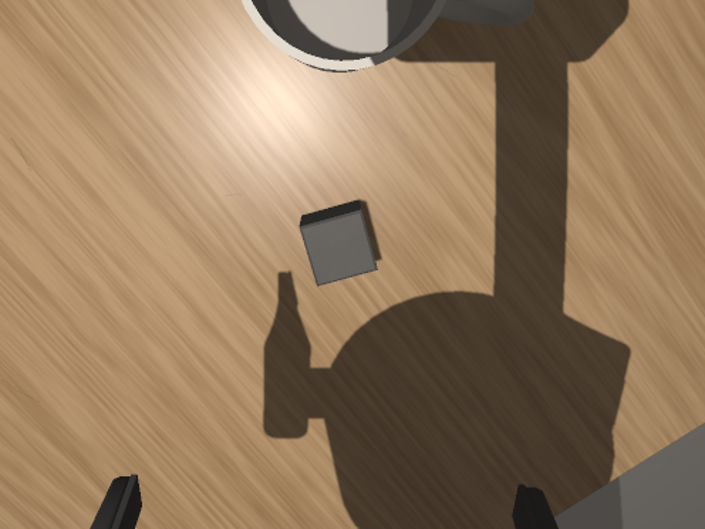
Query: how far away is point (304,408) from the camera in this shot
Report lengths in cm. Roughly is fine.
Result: 36
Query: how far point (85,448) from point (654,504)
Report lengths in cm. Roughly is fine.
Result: 126
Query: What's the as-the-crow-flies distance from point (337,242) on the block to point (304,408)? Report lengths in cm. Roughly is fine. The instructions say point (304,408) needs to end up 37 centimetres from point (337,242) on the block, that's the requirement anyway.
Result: 10
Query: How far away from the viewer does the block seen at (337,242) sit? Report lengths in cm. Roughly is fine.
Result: 31
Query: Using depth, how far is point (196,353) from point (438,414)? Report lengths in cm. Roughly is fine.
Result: 13
